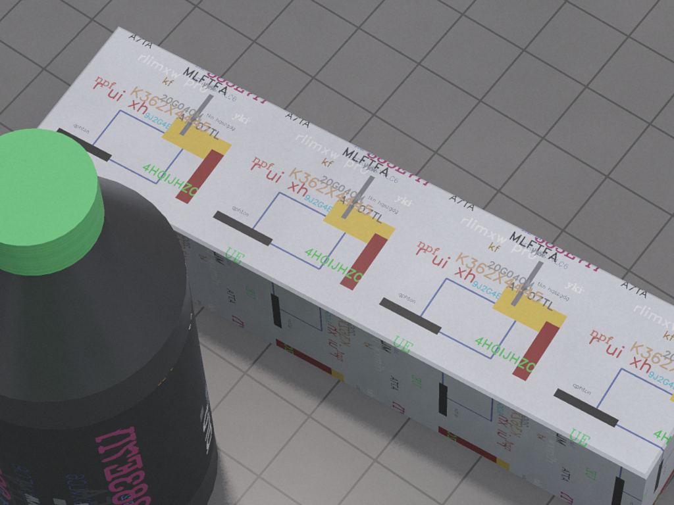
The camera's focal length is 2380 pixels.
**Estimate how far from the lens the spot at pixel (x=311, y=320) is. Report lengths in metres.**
0.628m

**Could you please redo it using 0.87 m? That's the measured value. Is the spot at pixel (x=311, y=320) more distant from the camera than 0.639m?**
yes

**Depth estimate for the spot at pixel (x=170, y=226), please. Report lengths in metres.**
0.776m

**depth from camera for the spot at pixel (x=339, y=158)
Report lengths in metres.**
0.887m

